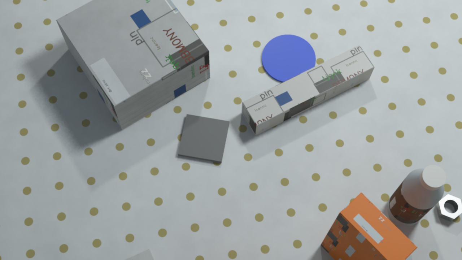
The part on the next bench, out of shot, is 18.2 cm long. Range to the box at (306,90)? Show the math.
True span ~ 21.2 cm
Edges: (246, 120), (368, 58)
Span in the image = sqrt((368 - 246)**2 + (120 - 58)**2) = 137 px
Focal length ~ 680 px
Distance = focal length * true span / span in the image = 680 * 21.2 / 137 = 105.2 cm
